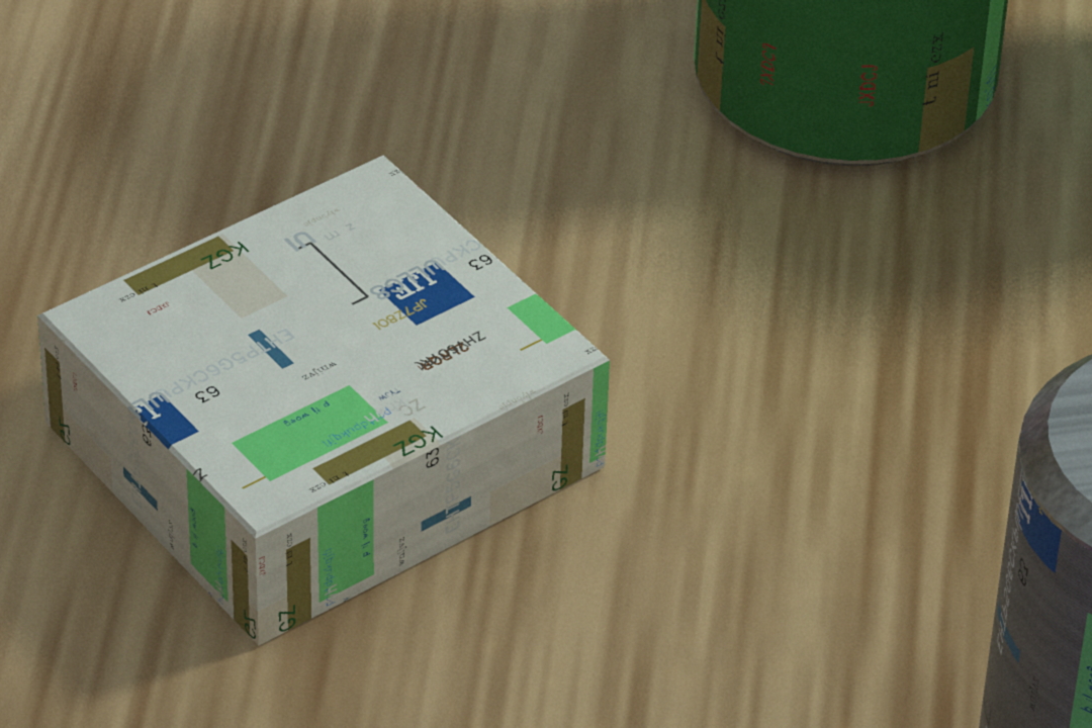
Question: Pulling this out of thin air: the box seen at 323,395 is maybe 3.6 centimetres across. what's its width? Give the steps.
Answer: Depth ~ 84.5 cm
Endpoints: (116, 497), (526, 285)
Apparent size = sqrt((526 - 116)**2 + (497 - 285)**2) = 462 px
Focal length ~ 4330 px
Real size = depth * apparent size / focal length = 84.5 * 462 / 4330 = 9.0 cm
